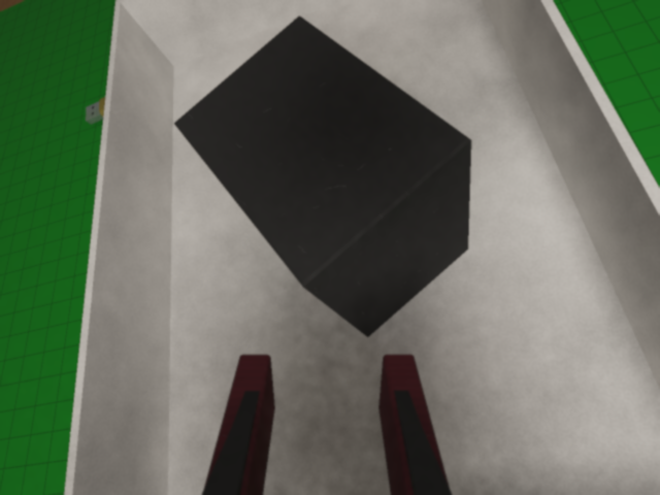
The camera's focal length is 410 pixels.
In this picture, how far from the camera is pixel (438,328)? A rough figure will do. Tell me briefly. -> The depth at pixel (438,328) is 0.16 metres.
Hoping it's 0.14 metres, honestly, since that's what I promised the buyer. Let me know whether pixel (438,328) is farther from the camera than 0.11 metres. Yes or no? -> Yes
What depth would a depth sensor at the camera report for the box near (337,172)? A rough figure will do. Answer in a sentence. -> The camera is separated from the box near (337,172) by 0.11 metres.
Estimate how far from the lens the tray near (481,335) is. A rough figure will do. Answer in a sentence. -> The camera sees the tray near (481,335) at a depth of 0.15 metres.
